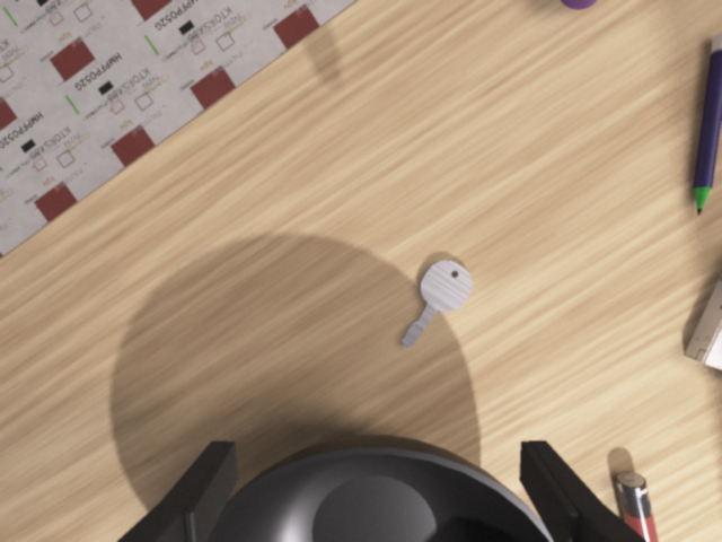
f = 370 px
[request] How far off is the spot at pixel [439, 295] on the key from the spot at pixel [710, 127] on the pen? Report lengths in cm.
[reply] approx. 16.5 centimetres
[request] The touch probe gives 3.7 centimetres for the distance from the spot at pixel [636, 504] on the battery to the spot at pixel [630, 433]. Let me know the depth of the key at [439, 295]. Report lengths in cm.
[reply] approx. 20.9 centimetres
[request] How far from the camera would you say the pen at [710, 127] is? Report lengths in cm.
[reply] approx. 19.4 centimetres
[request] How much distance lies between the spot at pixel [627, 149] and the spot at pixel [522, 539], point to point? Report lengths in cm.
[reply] approx. 21.1 centimetres
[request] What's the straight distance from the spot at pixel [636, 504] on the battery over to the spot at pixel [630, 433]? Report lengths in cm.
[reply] 3.7 centimetres
